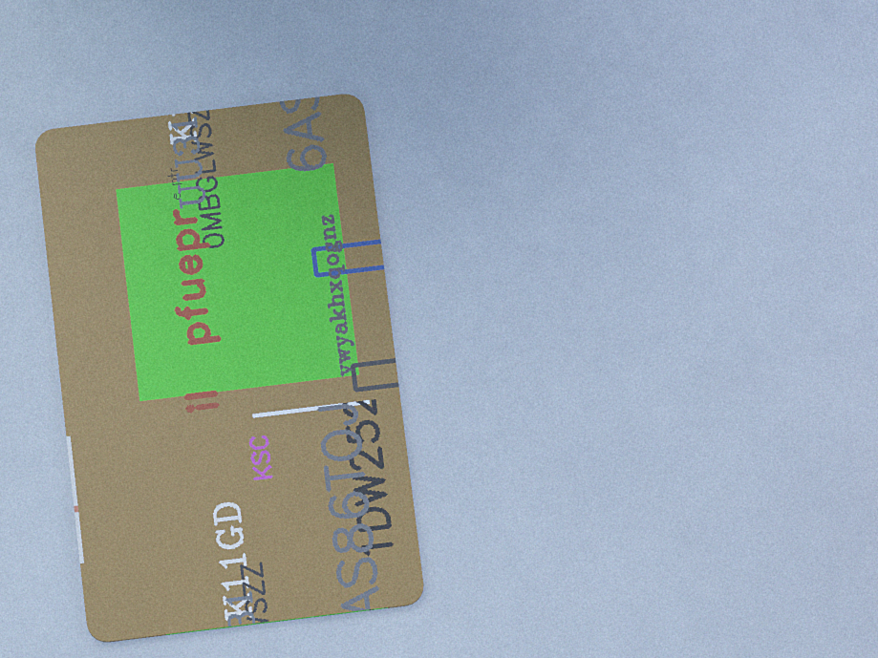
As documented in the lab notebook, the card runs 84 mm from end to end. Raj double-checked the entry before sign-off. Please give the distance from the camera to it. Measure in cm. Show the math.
True size ≈ 8.4 cm (given)
Edge pixels: (196, 112), (257, 624)
Apparent size = sqrt((257 - 196)^2 + (624 - 112)^2) = 516 px
Focal length ≈ 5530 px
Depth = focal length * true size / apparent size = 5530 * 8.4 / 516 = 90.0 cm
